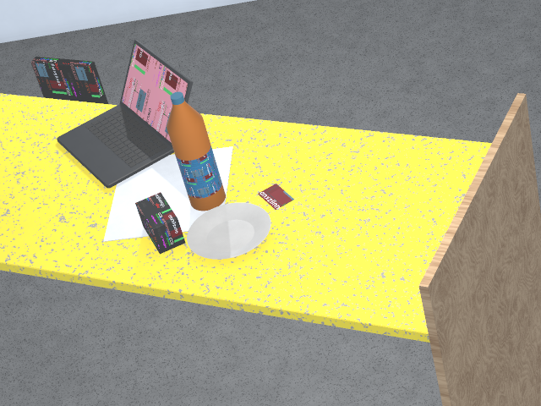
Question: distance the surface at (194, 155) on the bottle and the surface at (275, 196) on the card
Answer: 0.23 meters

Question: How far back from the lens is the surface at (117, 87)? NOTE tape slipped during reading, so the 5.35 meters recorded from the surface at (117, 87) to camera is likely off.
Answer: 5.54 meters

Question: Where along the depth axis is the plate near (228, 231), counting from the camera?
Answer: 3.41 meters

